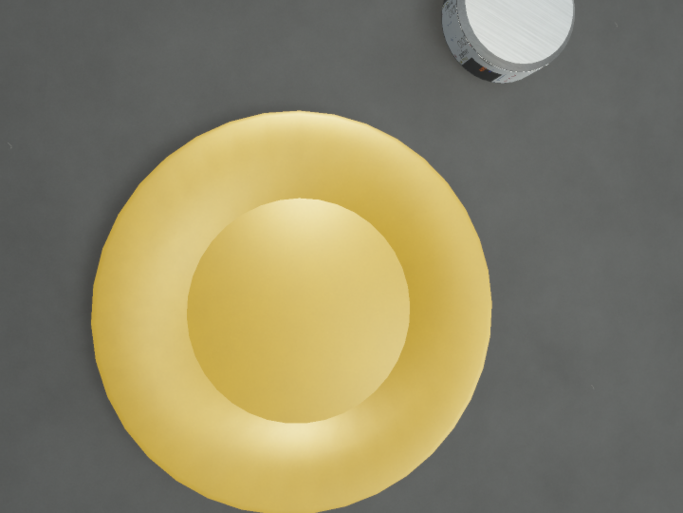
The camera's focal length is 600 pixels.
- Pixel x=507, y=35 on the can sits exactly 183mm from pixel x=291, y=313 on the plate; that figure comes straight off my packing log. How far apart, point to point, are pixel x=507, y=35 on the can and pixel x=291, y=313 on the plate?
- Using the given value, 183mm.
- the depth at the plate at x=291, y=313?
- Depth: 313mm.
